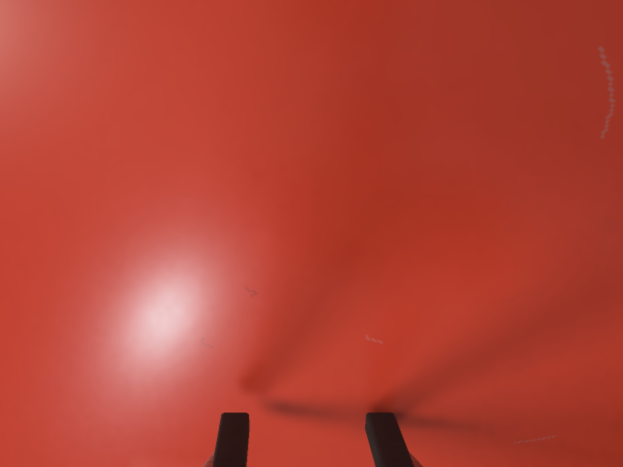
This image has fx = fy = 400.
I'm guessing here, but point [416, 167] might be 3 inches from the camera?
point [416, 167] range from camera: 4 inches
